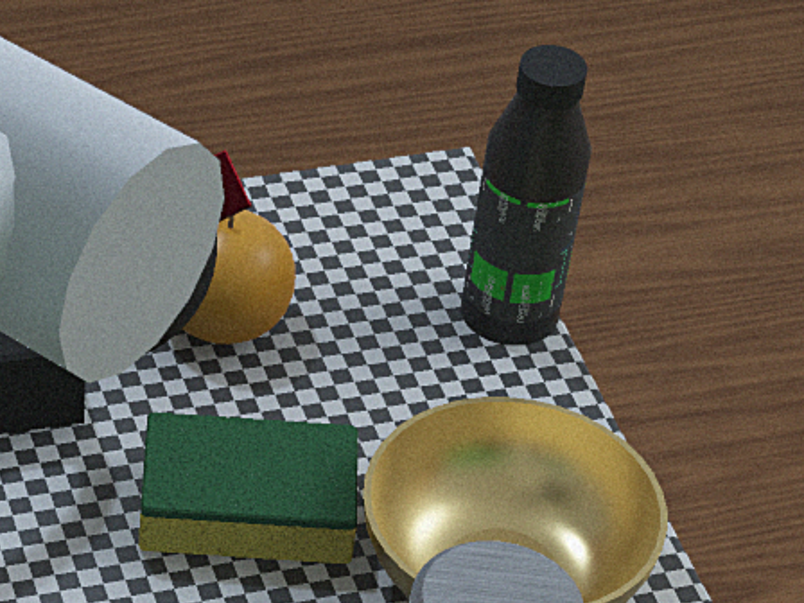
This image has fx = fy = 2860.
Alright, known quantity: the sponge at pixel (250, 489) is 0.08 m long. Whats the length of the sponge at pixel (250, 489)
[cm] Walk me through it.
Real span = 8.0 cm, as given
There's nothing to calculate: the length is 8.0 cm.
